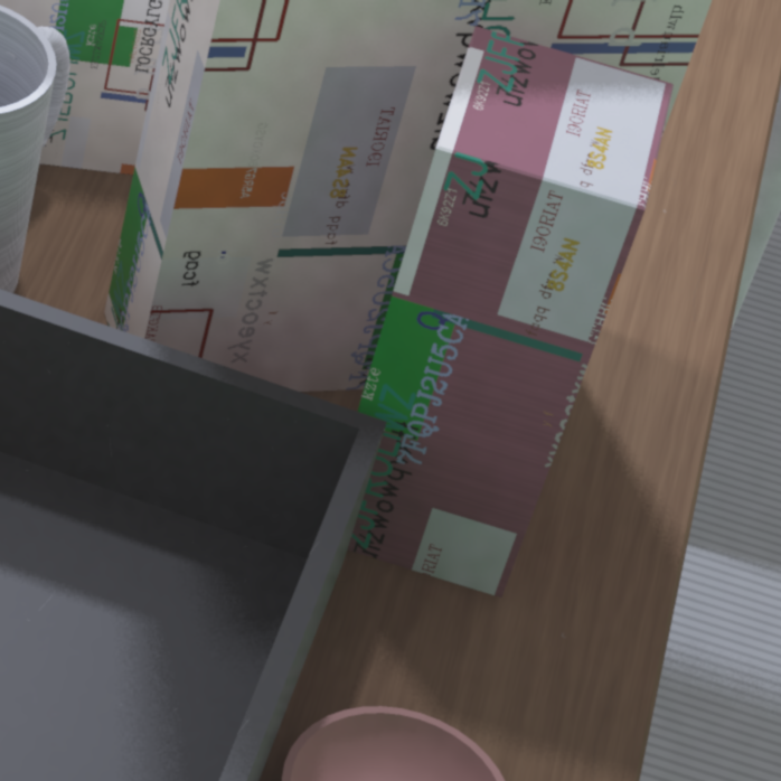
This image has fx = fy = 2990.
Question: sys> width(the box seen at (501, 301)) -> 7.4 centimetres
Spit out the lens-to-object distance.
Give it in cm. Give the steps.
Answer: Actual size ~ 7.4 cm, as given
Edges: (396, 283), (596, 343)
Size in pixels = sqrt((596 - 396)**2 + (343 - 283)**2) = 209 px
Distance from the camera = focal length * actual size / size in pixels = 2990 * 7.4 / 209 = 105.9 cm
